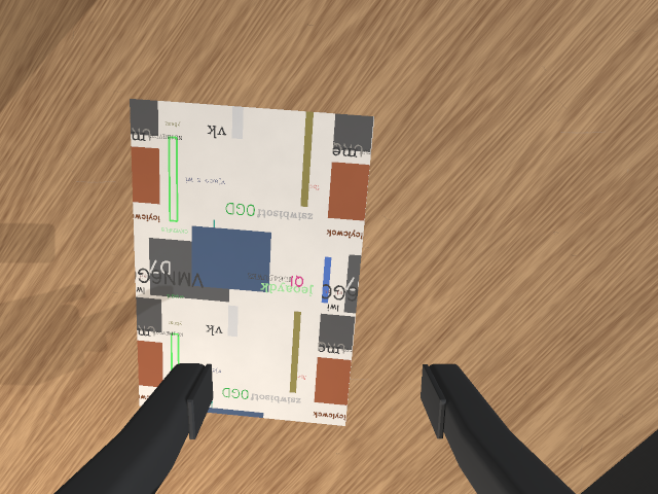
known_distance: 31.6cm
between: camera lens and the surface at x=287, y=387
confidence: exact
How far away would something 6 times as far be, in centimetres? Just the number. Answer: 189.6
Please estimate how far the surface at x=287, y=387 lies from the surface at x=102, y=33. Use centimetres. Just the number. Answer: 27
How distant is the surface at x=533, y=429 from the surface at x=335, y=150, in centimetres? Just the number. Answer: 25.1
